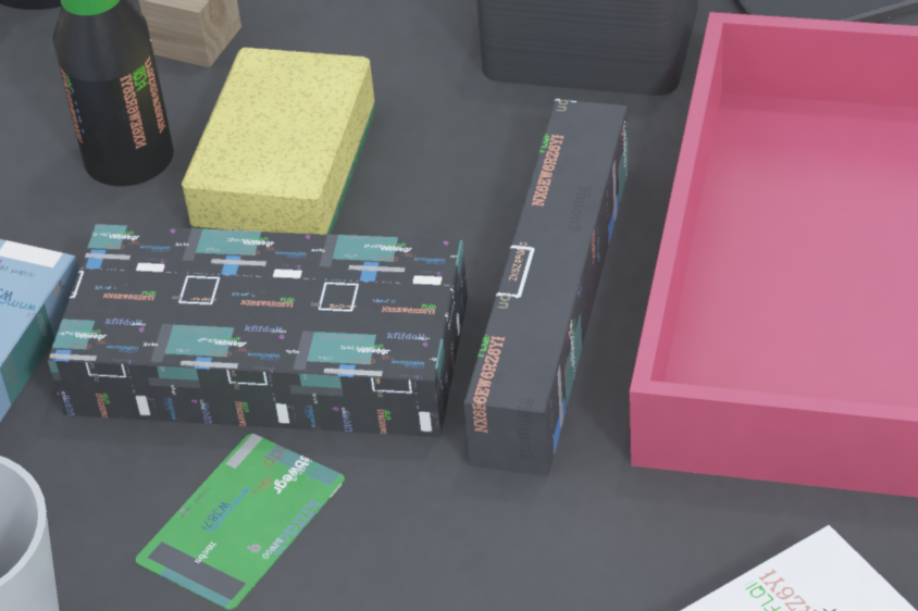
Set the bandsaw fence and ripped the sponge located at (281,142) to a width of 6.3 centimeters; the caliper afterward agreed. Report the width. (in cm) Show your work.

Physical size ≈ 6.3 cm (your figure)
There's nothing to calculate: the width is 6.3 cm.
